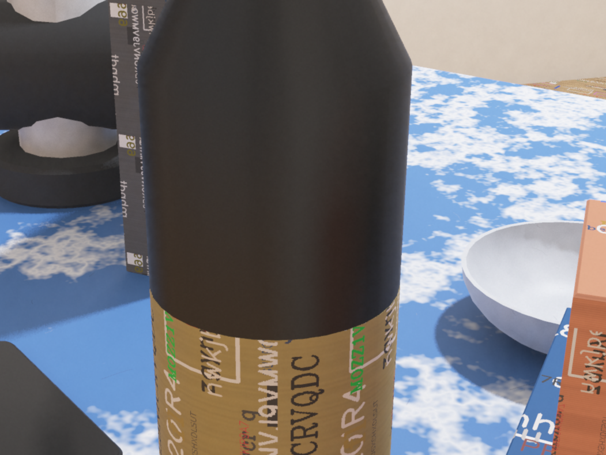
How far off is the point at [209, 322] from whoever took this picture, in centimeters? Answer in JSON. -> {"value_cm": 30.7}
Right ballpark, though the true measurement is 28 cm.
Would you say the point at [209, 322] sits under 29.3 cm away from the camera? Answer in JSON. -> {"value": true}
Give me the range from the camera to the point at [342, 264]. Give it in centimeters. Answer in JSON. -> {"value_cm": 27.4}
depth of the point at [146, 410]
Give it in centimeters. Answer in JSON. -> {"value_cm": 48.9}
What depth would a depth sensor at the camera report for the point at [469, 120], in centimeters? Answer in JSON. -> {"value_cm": 93.3}
